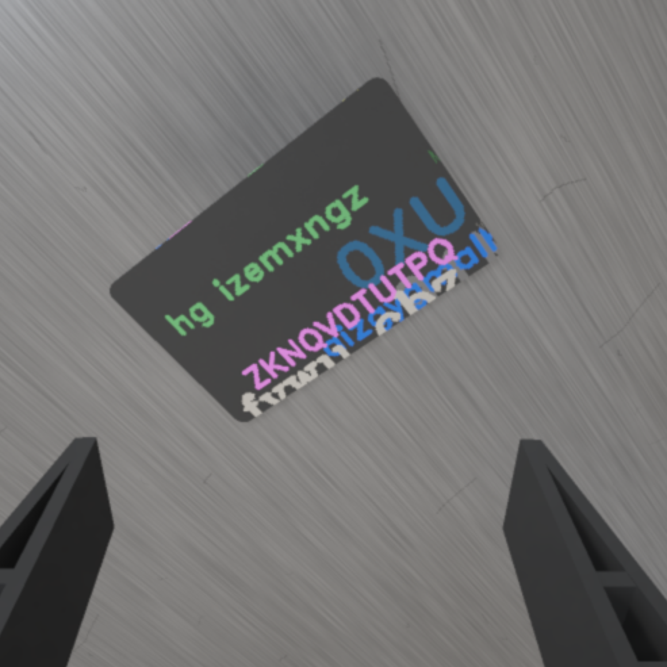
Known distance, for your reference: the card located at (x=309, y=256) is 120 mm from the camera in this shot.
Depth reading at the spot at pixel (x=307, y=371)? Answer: 132 mm
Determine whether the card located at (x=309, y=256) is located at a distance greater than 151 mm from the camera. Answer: no
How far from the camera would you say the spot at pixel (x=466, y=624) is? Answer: 170 mm
